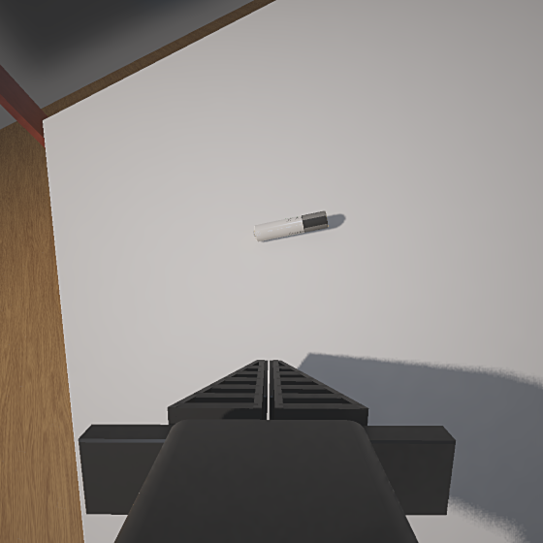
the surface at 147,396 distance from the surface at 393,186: 184 mm
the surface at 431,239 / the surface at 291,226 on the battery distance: 76 mm
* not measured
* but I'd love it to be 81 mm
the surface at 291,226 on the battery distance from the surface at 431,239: 76 mm
